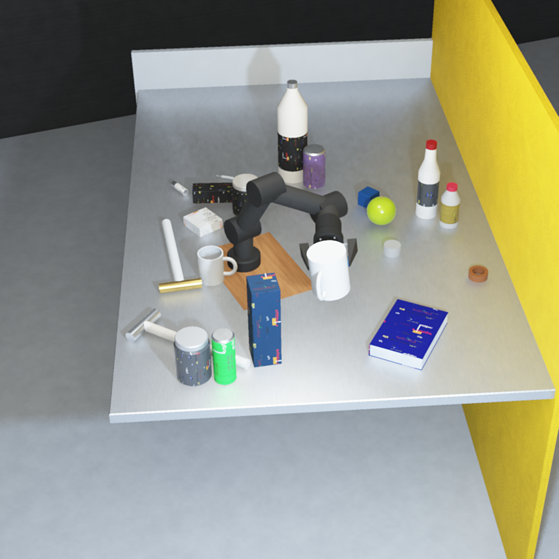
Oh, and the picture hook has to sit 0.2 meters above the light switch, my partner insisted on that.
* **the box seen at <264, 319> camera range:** 2.49 meters.
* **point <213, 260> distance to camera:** 2.78 meters.
